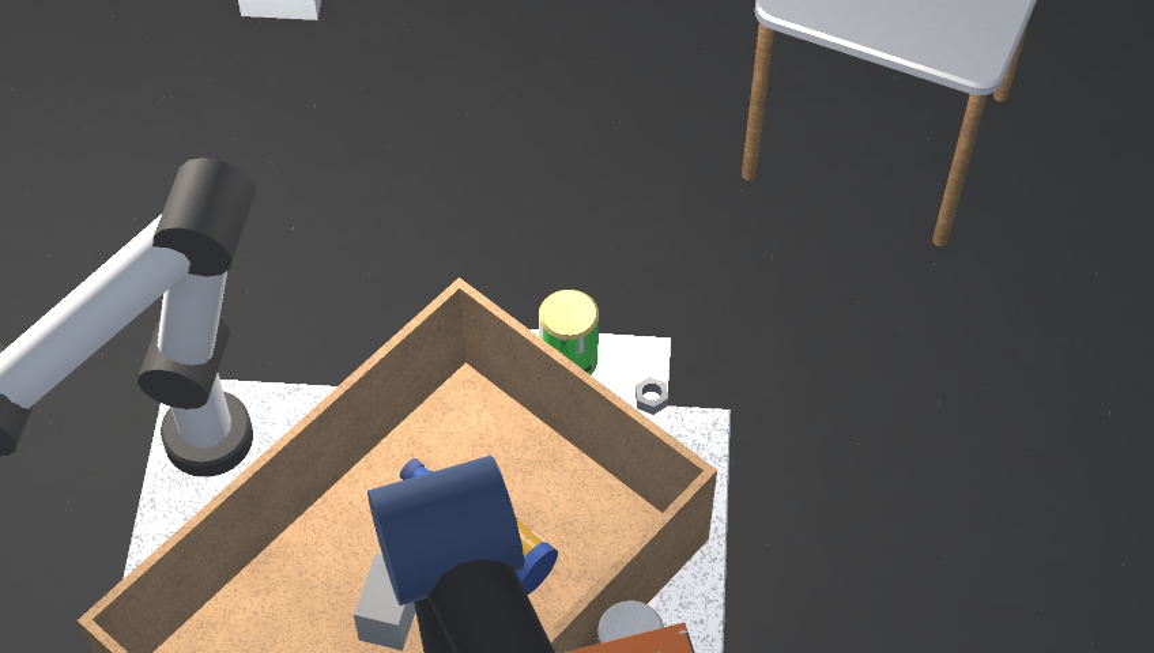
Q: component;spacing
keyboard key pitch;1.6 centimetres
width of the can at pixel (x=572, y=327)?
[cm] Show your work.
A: Distance from the camera ~ 242.0 cm
Endpoints: (539, 332), (598, 332)
Size in the image = 598 - 539 = 59 px
Focal length ~ 1980 px
Actual size = distance from the camera * size in the image / focal length = 242.0 * 59 / 1980 = 7.2 cm
